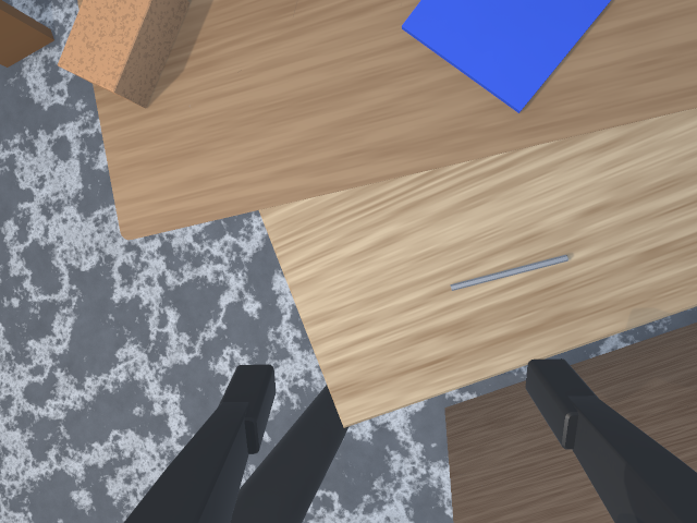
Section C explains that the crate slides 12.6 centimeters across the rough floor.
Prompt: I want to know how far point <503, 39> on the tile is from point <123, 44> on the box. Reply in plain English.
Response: Straight-line distance, point <503, 39> on the tile to point <123, 44> on the box: 26.7 centimeters.

